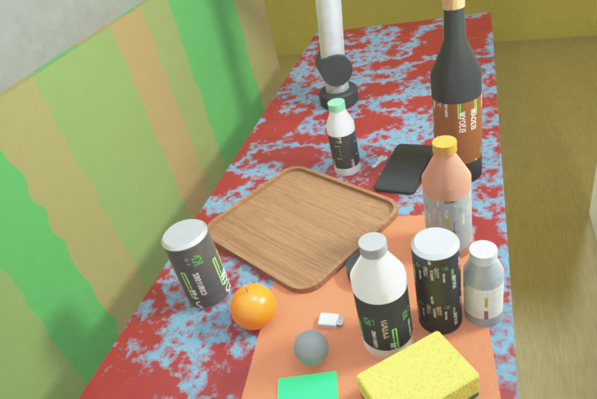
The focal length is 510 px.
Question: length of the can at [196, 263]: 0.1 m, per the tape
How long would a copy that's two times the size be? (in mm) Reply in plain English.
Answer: It works out to 200 millimetres.

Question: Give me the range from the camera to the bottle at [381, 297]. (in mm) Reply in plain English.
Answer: 418 millimetres from the camera.

